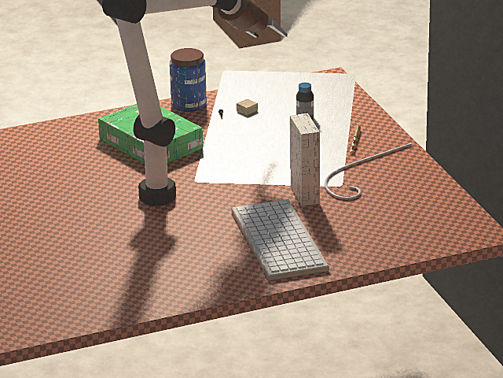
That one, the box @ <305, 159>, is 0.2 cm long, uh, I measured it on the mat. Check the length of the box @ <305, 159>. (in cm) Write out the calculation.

0.2 cm can't be right, so I'll go by the picture.
Depth ≈ 431.3 cm
Endpoints: (304, 113), (304, 205)
Size in pixels = 205 - 113 = 92 px
Focal length ≈ 1970 px
True size = depth × size in pixels / focal length = 431.3 × 92 / 1970 = 20.1 cm
